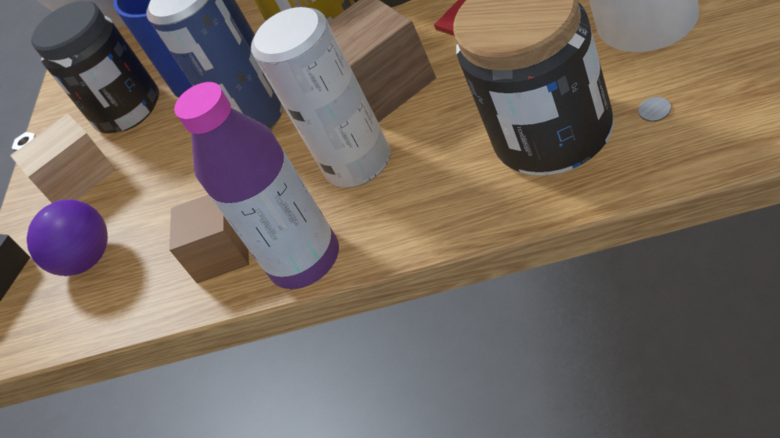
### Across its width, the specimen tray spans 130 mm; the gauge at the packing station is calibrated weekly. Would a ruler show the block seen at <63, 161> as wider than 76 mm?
No

